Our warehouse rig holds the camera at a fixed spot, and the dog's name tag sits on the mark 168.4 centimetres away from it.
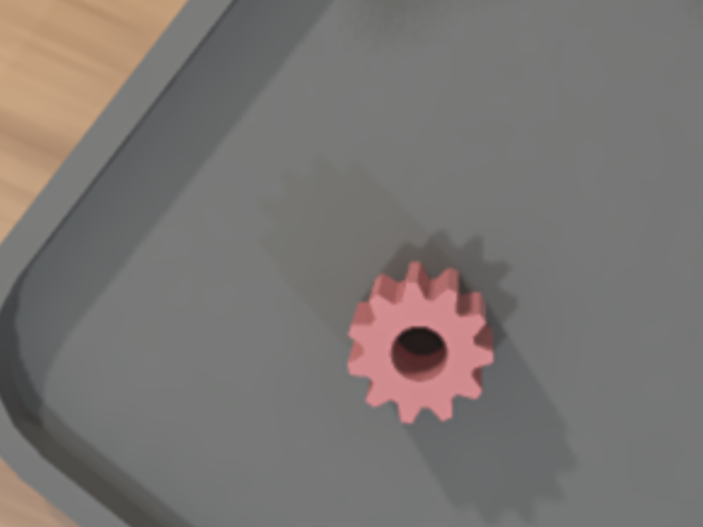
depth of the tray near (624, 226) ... 29.1 centimetres
